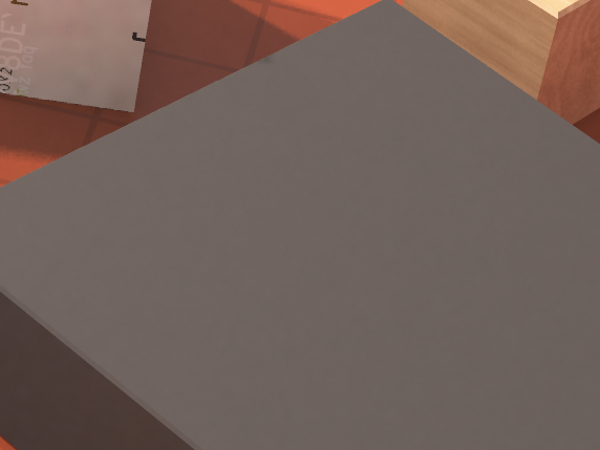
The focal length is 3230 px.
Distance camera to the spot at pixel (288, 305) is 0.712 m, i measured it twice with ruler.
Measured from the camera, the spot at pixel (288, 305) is 0.712 m away.
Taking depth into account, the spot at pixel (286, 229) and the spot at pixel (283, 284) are 0.019 m apart.
